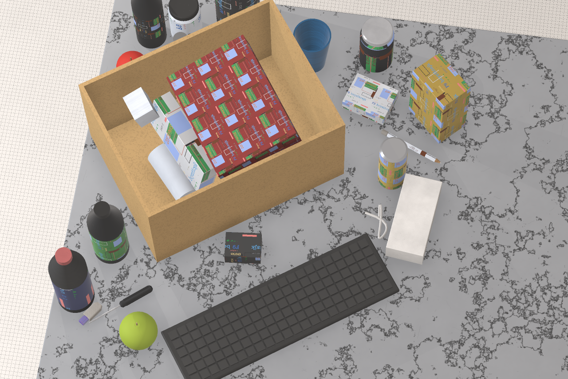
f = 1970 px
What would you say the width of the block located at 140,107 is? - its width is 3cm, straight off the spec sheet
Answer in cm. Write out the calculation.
Real size ~ 3.0 cm, as given
No estimate is needed, so the answer is 3.0 cm.
